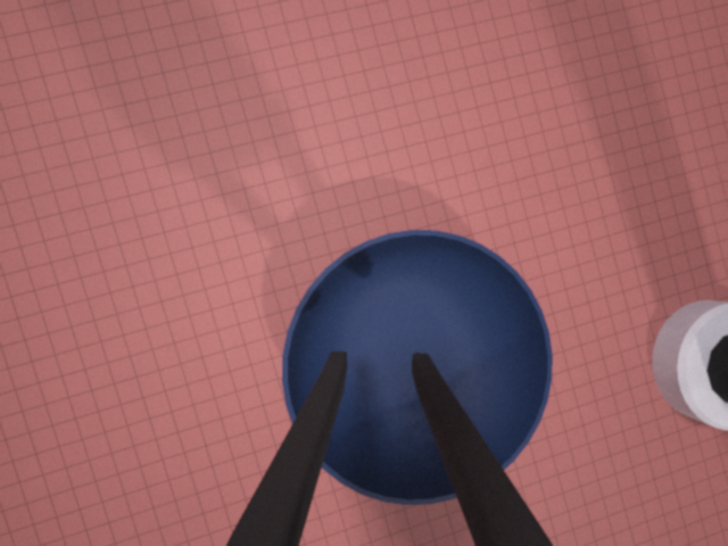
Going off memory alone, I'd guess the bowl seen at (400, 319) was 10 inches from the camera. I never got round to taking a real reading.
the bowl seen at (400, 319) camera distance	8 inches
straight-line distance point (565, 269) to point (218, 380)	10 inches
